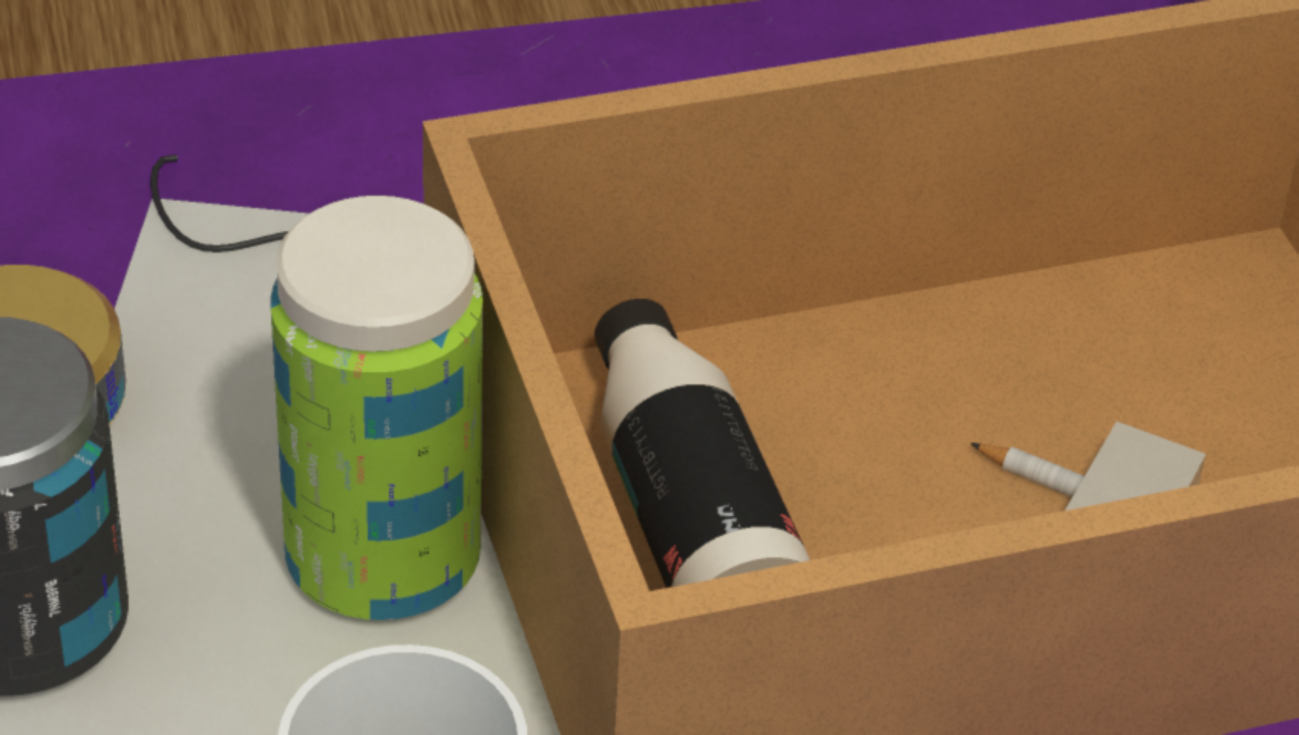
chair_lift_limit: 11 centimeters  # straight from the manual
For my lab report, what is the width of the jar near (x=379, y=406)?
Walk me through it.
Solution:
Distance from the camera ≈ 106.7 cm
Endpoints: (276, 408), (481, 408)
Span in pixels = 481 - 276 = 205 px
Focal length ≈ 3080 px
Physical span = distance from the camera * span in pixels / focal length = 106.7 * 205 / 3080 = 7.1 cm
